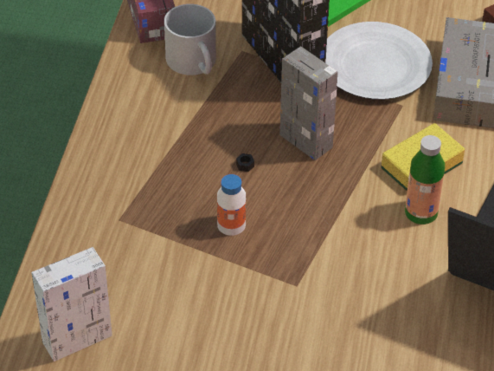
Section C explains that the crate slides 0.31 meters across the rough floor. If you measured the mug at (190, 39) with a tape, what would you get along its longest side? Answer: Roughly 0.12 meters
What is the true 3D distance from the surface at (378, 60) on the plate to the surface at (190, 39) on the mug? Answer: Roughly 0.33 meters
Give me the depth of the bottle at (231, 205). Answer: Roughly 2.2 meters
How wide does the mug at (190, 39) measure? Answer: Roughly 0.08 meters
